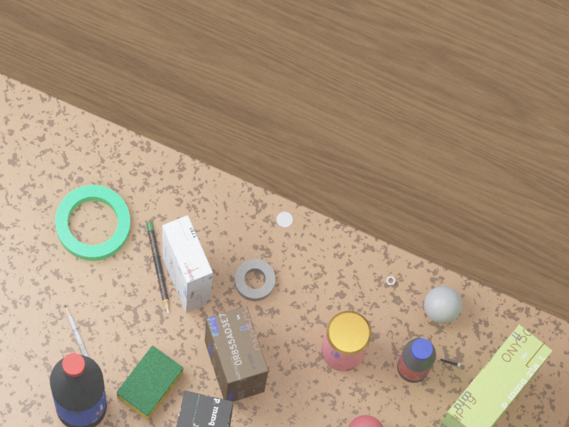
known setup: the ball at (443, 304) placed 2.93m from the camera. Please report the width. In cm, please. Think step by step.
Depth: about 293.0 cm (from the question)
Opposite edges: (429, 291), (456, 318)
Apparent size = sqrt((456 - 429)^2 + (318 - 291)^2) = 38 px
Focal length: about 2370 px
True size = depth * apparent size / focal length = 293.0 * 38 / 2370 = 4.7 cm
